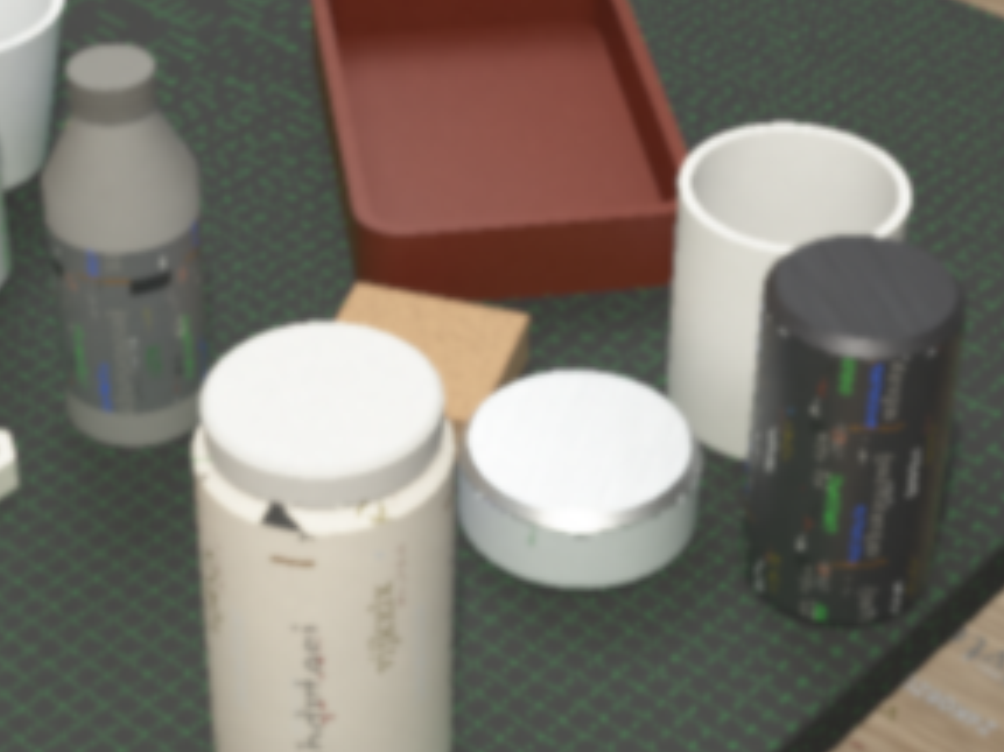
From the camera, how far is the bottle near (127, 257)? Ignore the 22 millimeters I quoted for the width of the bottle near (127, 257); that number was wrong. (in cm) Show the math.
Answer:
Physical span ≈ 5.3 cm
Endpoints: (51, 250), (201, 239)
Apparent span = sqrt((201 - 51)^2 + (250 - 239)^2) = 150 px
Focal length ≈ 2600 px
Depth = focal length * physical span / apparent span = 2600 * 5.3 / 150 = 91.9 cm
